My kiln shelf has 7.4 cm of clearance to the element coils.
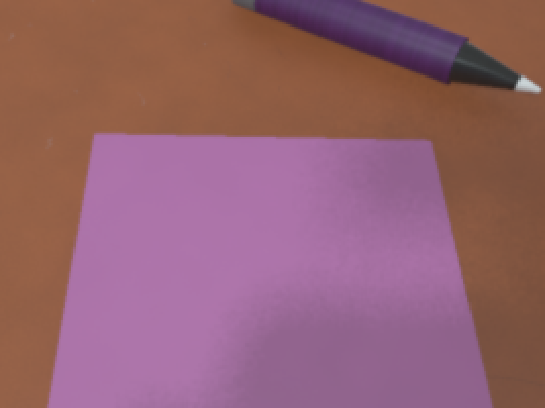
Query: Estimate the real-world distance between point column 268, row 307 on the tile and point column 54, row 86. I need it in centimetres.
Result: 11.6 cm
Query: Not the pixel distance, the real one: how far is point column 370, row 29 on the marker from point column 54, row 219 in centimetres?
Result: 12.6 cm
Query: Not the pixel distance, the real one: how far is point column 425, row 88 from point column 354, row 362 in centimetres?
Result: 11.5 cm
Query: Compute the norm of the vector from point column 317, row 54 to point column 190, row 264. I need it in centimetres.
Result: 10.7 cm
